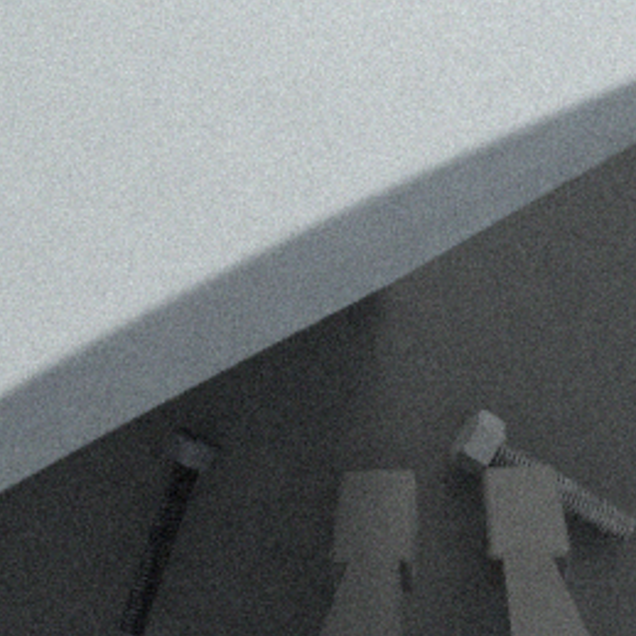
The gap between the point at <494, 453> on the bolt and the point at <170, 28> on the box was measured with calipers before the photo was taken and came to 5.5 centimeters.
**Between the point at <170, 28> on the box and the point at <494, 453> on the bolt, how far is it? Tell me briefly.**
5.5 centimeters

